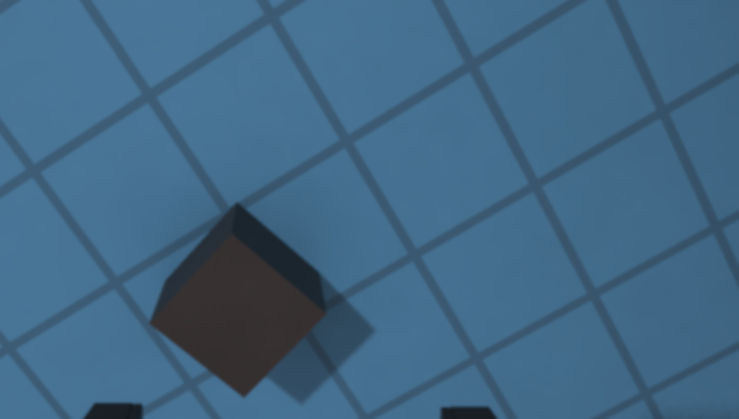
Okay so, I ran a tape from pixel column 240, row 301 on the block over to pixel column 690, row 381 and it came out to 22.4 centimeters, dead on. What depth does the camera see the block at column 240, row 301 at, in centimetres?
29.5

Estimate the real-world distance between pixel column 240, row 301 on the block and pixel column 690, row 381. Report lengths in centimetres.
22.4

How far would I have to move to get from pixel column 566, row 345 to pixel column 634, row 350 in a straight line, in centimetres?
3.2

